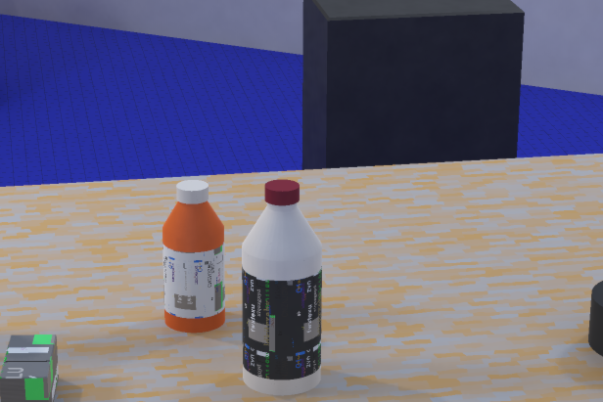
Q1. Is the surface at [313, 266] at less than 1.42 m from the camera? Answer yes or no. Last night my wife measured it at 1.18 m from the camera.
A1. Yes

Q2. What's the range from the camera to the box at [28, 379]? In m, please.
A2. About 1.15 m

